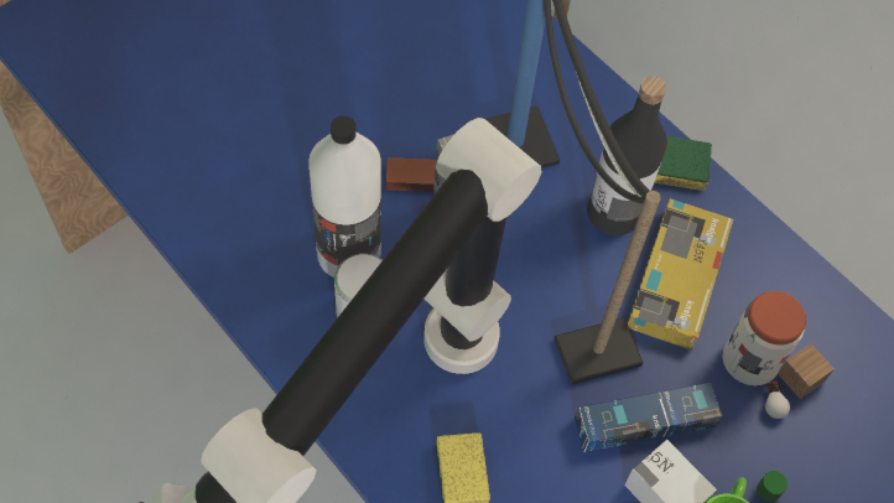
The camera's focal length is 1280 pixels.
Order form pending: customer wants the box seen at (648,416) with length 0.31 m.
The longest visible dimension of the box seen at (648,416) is 0.18 m.
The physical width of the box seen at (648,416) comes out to 0.05 m.
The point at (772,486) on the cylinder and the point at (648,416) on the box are 0.17 m apart.
